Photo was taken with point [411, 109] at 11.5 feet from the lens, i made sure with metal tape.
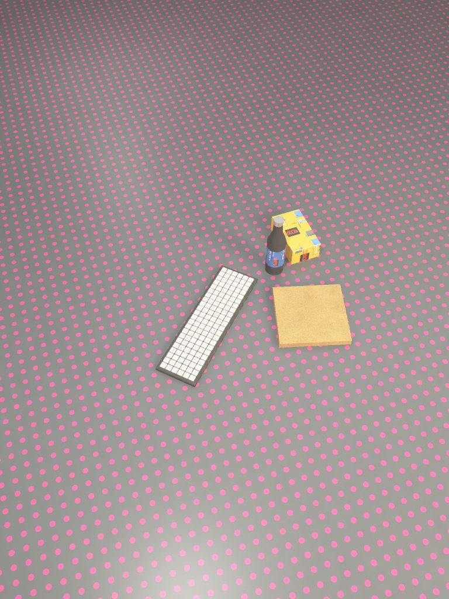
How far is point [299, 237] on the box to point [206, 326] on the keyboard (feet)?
2 feet

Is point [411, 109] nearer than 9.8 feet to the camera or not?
nope

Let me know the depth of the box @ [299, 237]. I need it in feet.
9.2 feet

